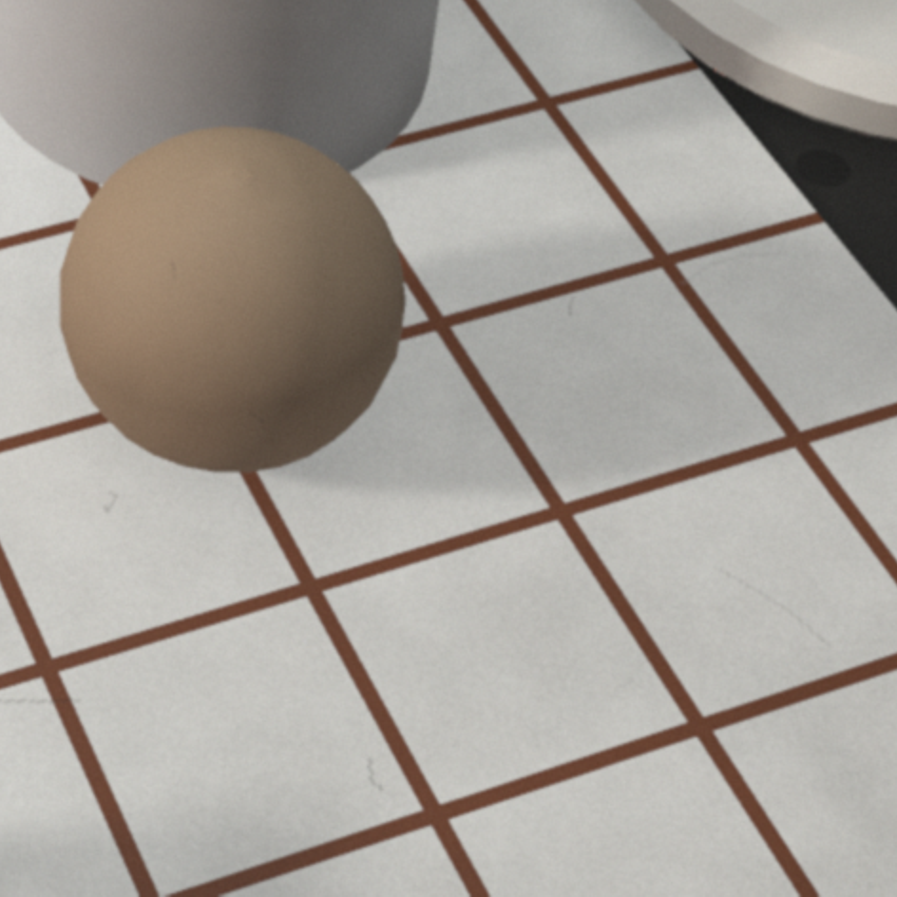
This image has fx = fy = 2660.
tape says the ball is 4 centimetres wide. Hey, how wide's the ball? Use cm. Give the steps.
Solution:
Actual size = 4.0 cm (from the question)
No estimate is needed, so the answer is 4.0 cm.
